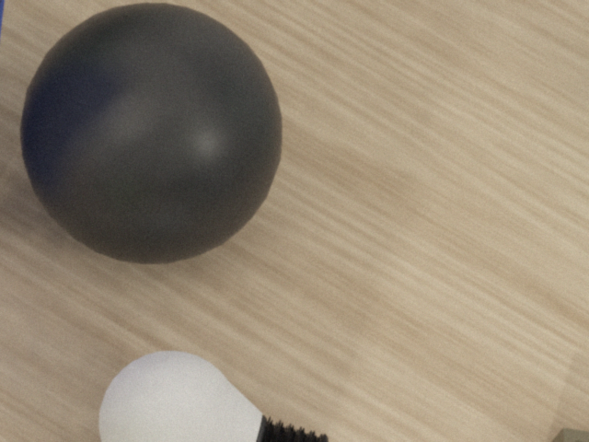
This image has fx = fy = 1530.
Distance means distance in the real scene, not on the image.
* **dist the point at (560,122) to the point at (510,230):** 48 millimetres
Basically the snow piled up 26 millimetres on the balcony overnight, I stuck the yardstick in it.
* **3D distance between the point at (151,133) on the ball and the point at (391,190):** 105 millimetres
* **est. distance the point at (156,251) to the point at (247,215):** 25 millimetres
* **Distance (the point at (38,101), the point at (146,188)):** 36 millimetres
